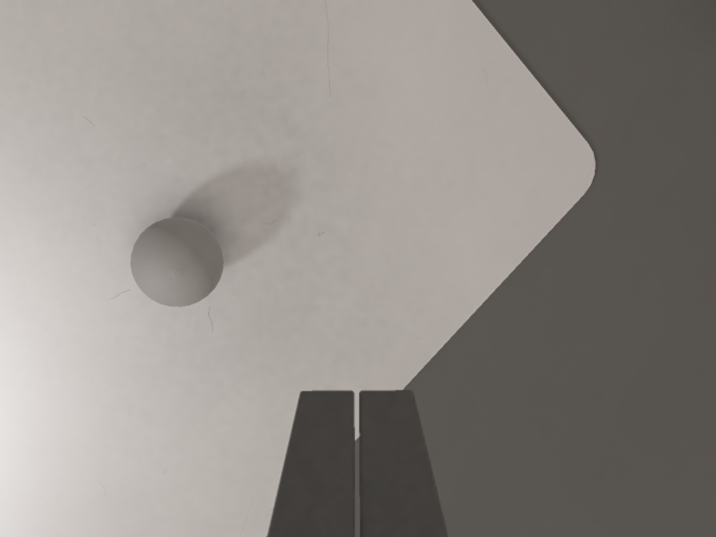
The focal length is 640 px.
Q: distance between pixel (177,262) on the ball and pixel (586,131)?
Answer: 147 millimetres.
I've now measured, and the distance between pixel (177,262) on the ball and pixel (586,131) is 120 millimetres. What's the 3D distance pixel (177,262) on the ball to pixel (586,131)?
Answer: 120 millimetres.
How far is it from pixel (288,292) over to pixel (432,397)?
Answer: 56 millimetres.
